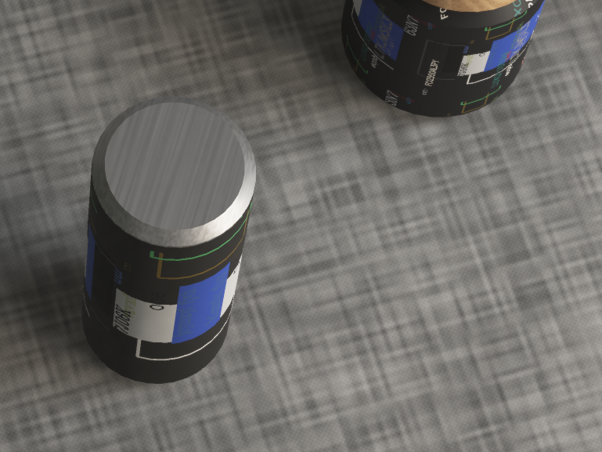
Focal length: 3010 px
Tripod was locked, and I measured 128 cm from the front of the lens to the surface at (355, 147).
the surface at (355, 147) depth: 128 cm
